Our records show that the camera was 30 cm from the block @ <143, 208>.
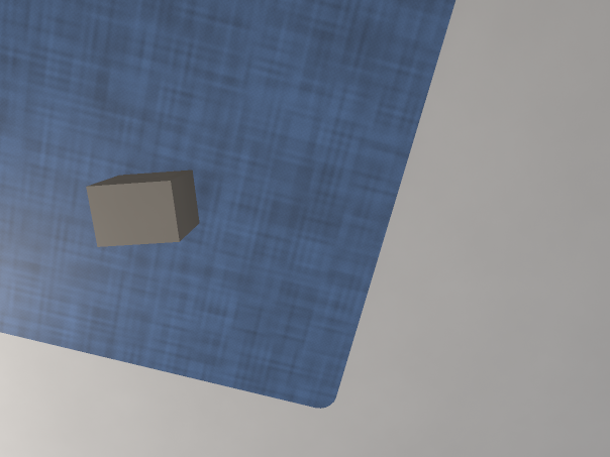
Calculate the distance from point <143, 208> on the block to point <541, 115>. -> It comes to 26.5 cm.
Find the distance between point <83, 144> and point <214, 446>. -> I get 25.6 cm.
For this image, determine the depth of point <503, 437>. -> Depth: 38.7 cm.
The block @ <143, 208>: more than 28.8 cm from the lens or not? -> yes
